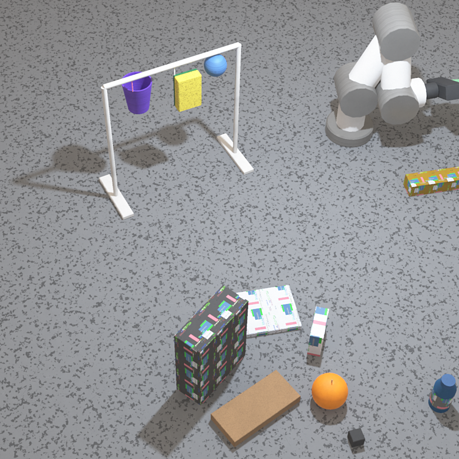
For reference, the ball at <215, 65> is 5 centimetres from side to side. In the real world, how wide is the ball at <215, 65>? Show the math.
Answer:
Real size ≈ 5.0 cm (given)
There's nothing to calculate: the width is 5.0 cm.
